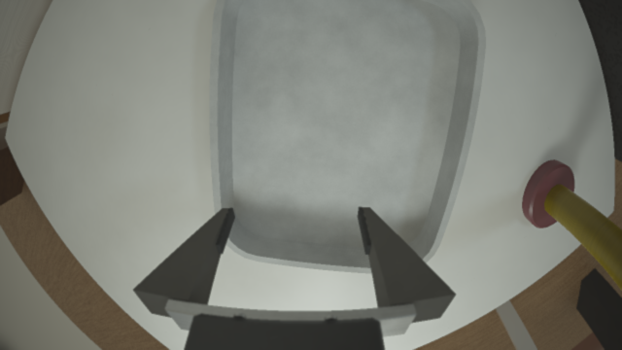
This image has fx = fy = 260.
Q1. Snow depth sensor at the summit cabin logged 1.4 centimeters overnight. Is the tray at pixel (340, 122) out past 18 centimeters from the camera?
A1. yes

